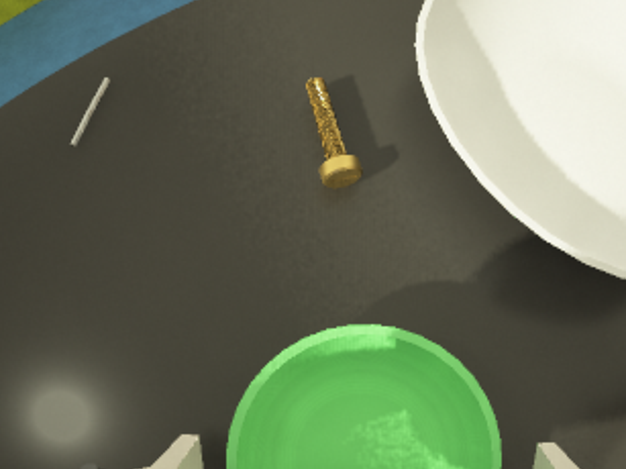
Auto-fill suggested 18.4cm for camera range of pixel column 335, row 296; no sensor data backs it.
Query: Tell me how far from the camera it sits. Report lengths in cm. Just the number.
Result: 16.9
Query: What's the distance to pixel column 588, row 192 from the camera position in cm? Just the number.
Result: 18.2
